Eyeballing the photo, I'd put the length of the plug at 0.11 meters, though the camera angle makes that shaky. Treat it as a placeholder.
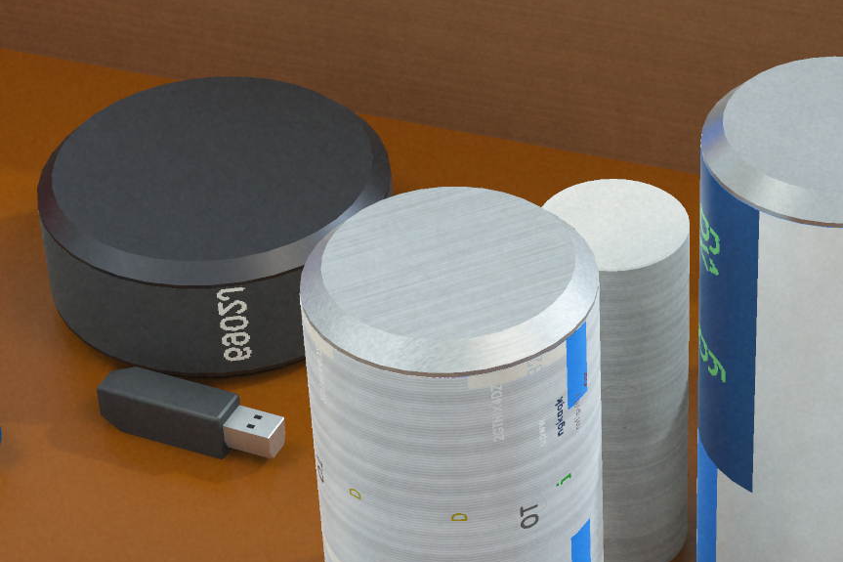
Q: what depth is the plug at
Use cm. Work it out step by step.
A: True size ≈ 4.6 cm
Opposite edges: (97, 391), (283, 441)
Size in pixels = √((283 − 97)² + (441 − 391)²) = 193 px
Focal length ≈ 3040 px
Depth = focal length × true size / size in pixels = 3040 × 4.6 / 193 = 72.5 cm
